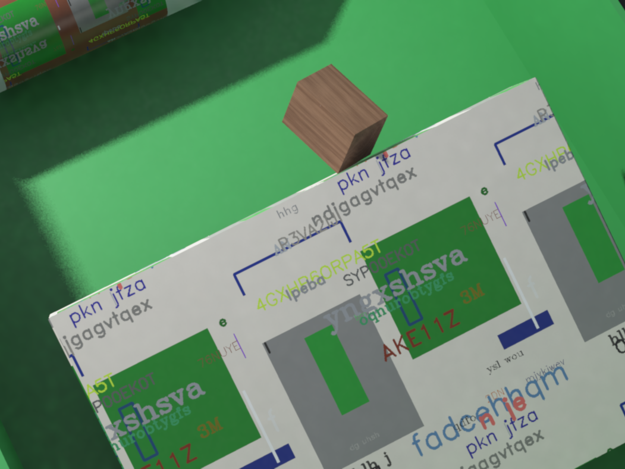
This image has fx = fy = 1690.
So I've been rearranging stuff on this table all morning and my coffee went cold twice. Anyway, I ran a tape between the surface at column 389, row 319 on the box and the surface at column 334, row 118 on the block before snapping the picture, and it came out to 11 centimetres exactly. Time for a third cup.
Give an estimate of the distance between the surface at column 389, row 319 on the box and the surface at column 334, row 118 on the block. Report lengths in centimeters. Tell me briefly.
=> Straight line: 11 centimetres.
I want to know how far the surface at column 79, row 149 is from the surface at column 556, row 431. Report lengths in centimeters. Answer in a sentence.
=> I get 34.3 centimetres.
